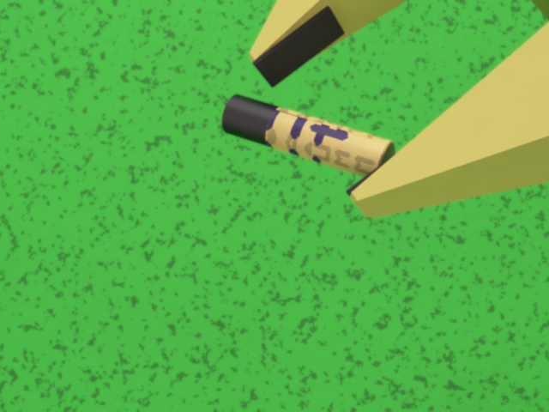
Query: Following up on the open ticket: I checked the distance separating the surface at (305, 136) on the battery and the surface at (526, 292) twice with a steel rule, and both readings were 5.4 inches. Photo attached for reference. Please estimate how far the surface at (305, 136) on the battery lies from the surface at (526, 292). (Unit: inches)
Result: You said it's 5.4 inches.
